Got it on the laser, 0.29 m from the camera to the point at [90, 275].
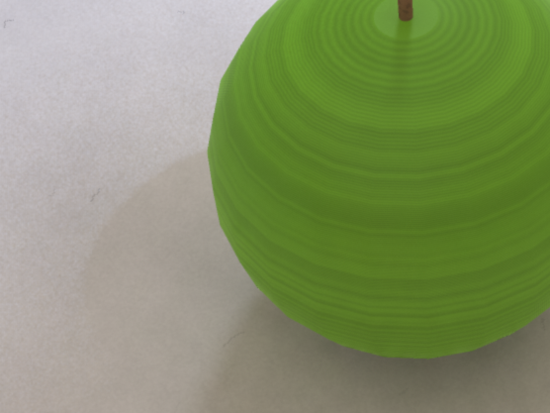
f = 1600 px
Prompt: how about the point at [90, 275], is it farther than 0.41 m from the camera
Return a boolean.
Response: false

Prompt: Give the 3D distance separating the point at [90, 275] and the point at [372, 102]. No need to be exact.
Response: approx. 0.08 m

